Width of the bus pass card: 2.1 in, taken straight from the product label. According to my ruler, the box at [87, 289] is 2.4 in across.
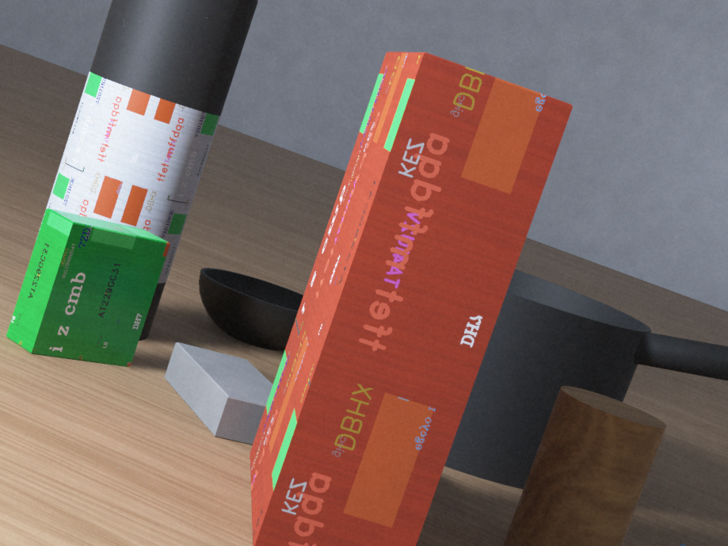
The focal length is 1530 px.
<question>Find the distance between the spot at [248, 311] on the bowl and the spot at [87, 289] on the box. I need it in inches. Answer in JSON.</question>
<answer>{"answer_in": 7.2}</answer>
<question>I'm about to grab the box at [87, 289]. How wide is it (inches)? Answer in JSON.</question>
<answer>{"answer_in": 2.4}</answer>
